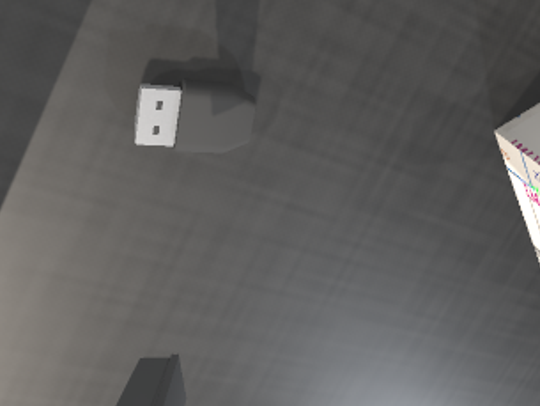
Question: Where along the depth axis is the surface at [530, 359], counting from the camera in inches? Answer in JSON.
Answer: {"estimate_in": 10.3}

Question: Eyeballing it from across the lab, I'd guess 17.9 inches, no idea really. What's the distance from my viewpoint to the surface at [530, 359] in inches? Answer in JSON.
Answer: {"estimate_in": 10.3}

